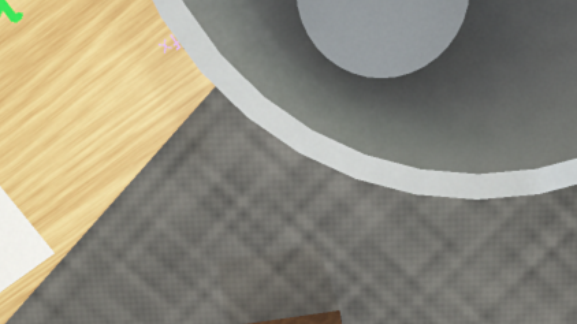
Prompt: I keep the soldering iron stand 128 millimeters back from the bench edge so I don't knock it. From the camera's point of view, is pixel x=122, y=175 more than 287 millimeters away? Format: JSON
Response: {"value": false}

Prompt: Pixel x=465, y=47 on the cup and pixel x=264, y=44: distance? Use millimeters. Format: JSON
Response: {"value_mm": 80}

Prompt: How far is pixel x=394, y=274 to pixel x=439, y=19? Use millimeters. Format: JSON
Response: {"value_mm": 83}

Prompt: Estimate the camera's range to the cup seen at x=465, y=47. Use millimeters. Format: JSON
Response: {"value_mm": 149}

